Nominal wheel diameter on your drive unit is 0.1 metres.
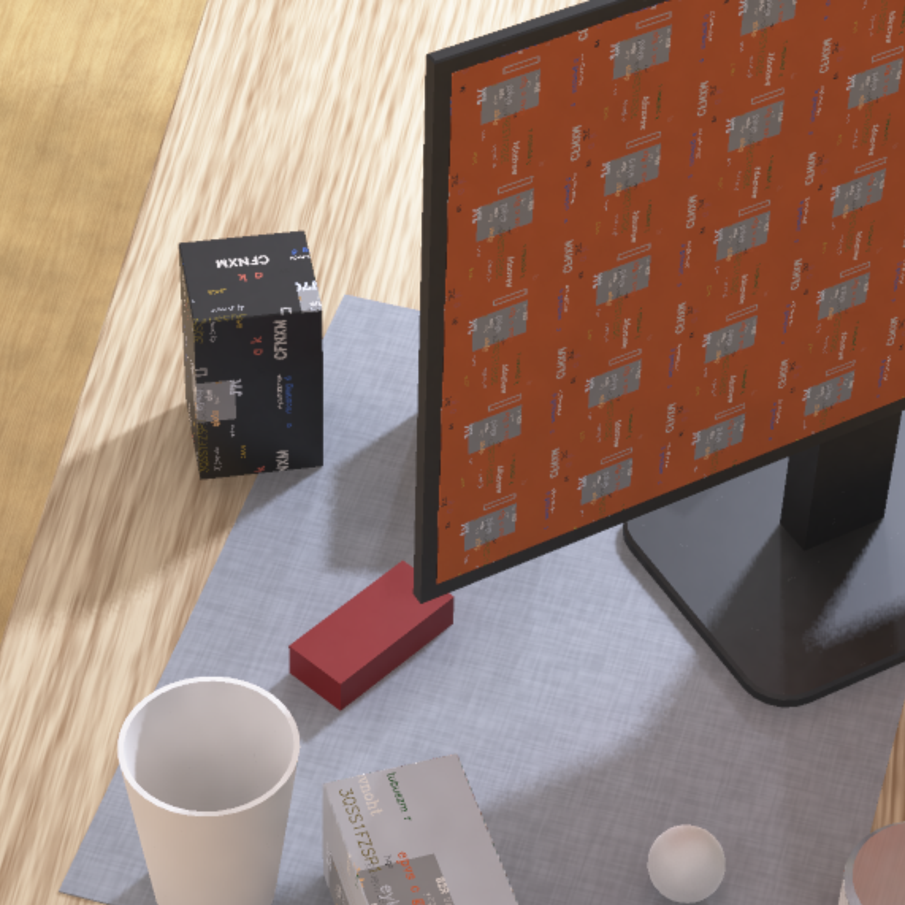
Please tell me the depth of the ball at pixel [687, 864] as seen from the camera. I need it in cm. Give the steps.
Real span ≈ 3.9 cm
Edges: (659, 836), (714, 891)
Span in the image = √((714 - 659)² + (891 - 836)²) = 78 px
Focal length ≈ 3230 px
Distance from the camera = focal length · real span / span in the image = 3230 · 3.9 / 78 = 161.5 cm
